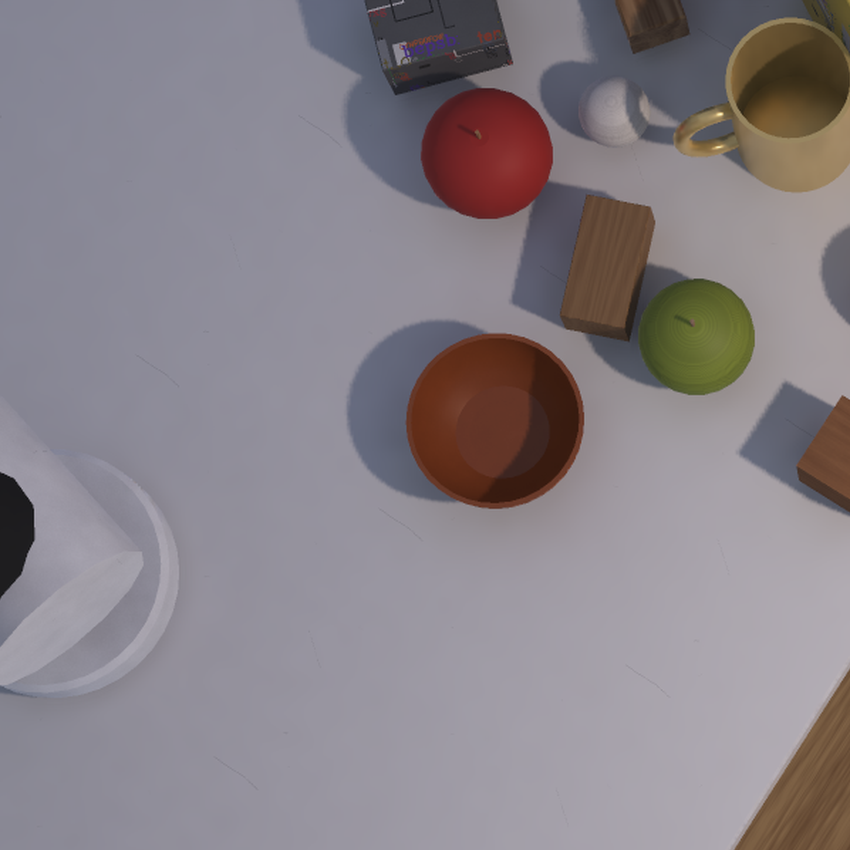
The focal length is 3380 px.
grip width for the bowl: 0.1m
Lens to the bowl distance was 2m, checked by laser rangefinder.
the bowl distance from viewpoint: 2m
